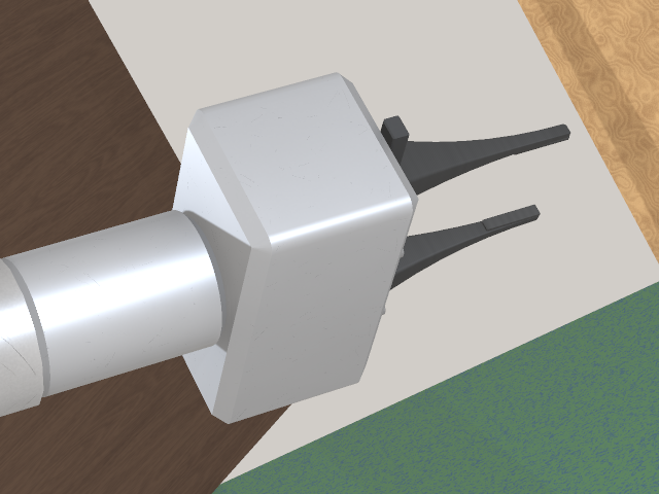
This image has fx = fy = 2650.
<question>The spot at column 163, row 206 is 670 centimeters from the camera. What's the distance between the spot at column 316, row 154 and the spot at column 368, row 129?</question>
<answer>2.5 centimeters</answer>
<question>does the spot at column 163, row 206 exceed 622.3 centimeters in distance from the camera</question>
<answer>yep</answer>
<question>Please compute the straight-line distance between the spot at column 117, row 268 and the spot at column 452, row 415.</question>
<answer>496 centimeters</answer>
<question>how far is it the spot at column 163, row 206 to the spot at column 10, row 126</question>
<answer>56.5 centimeters</answer>
